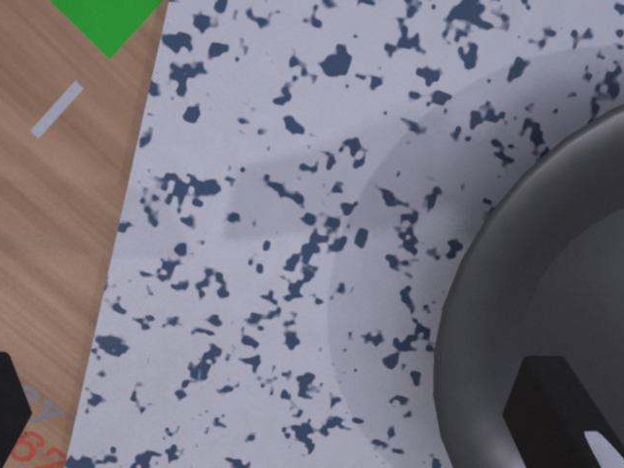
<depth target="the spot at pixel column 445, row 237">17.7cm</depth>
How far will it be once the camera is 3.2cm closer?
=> 14.5cm
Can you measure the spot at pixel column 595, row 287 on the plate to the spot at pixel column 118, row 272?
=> 17.7cm
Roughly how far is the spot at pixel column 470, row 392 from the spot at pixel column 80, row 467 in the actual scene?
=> 15.4cm
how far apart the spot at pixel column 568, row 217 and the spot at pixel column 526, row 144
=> 3cm
